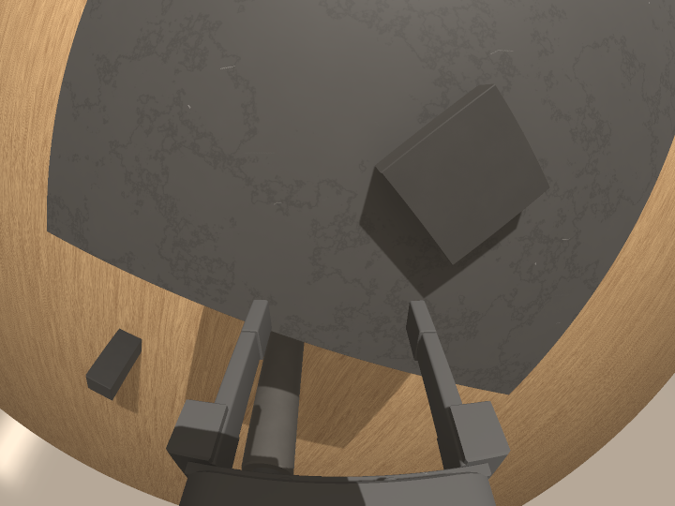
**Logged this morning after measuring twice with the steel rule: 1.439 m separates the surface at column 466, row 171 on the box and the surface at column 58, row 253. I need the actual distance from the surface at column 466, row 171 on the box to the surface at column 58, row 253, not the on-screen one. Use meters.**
1.439 m

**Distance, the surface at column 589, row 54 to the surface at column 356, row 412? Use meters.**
approx. 1.474 m

